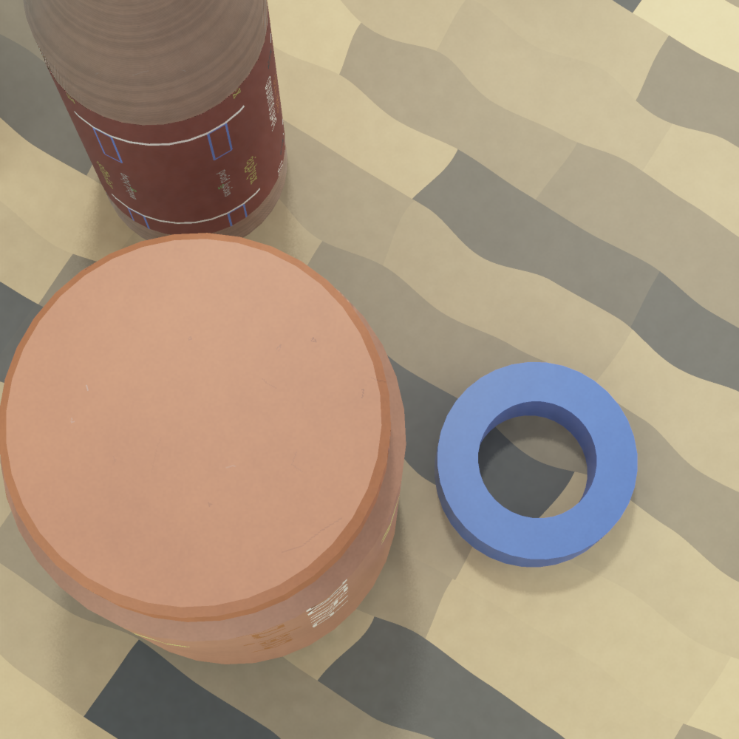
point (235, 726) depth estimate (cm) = 43.7
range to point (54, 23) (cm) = 35.1
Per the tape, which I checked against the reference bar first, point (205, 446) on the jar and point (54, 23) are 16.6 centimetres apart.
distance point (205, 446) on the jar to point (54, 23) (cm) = 16.6
